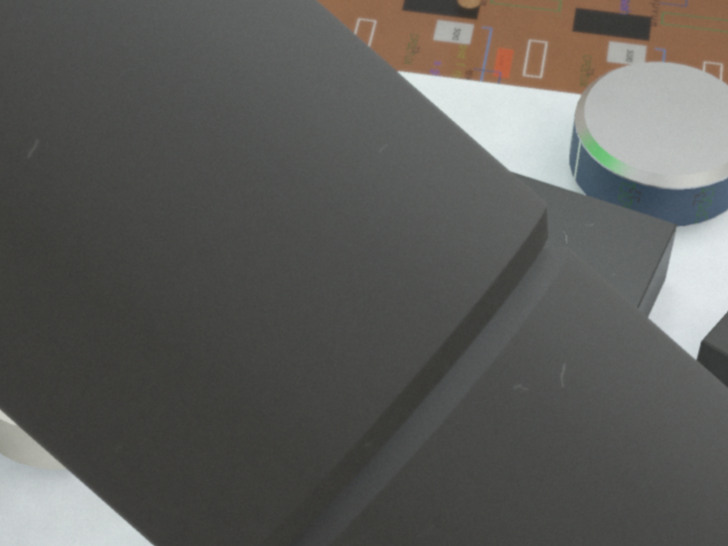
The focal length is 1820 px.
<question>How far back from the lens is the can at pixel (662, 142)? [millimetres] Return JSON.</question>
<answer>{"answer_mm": 844}</answer>
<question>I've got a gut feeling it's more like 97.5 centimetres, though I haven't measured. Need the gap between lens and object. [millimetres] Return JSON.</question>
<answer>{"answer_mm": 844}</answer>
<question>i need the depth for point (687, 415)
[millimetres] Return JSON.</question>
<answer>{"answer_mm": 238}</answer>
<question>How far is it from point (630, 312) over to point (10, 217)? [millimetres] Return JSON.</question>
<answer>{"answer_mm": 84}</answer>
